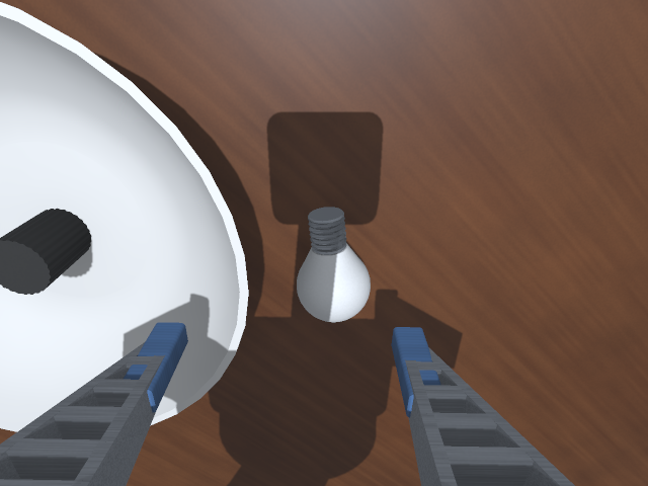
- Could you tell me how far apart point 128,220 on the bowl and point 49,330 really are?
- around 7.1 centimeters
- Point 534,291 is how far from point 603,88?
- around 8.6 centimeters
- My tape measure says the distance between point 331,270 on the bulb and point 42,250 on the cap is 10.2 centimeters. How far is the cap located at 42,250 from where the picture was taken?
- around 13.7 centimeters
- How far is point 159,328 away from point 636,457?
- around 28.3 centimeters
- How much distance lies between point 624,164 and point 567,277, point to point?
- around 5.3 centimeters
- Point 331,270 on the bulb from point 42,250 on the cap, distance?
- 10.2 centimeters
